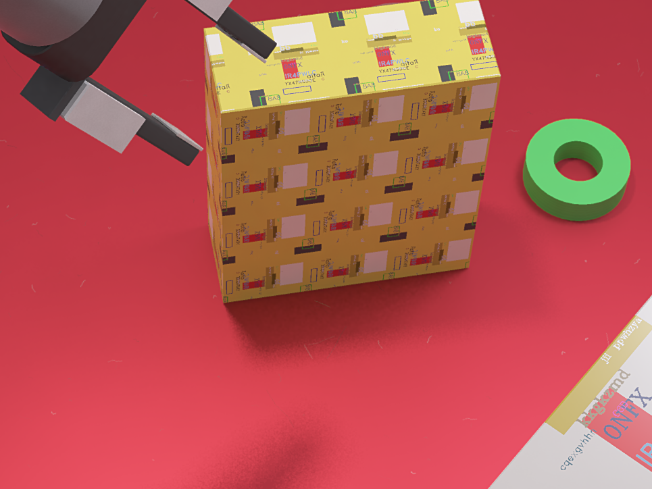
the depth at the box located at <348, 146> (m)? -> The distance between the lens and the box located at <348, 146> is 1.2 m.
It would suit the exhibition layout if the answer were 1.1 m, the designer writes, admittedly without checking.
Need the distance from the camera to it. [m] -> The distance between the lens and the box located at <348, 146> is 1.2 m.
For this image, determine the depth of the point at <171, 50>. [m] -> The camera sees the point at <171, 50> at a depth of 1.4 m.
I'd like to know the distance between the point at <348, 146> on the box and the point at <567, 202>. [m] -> Going straight from the point at <348, 146> on the box to the point at <567, 202> covers 0.2 m.
